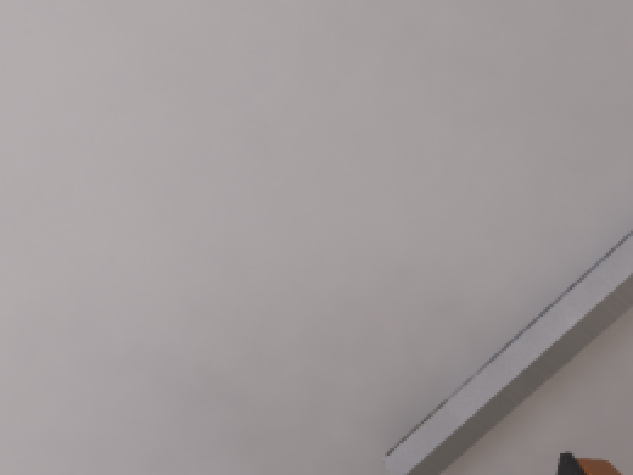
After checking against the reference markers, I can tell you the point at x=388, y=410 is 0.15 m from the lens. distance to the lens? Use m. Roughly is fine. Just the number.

0.15

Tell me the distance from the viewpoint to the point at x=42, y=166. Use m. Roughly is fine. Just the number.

0.12

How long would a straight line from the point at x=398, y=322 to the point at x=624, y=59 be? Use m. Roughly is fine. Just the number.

0.05

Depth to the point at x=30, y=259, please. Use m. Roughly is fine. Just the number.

0.13

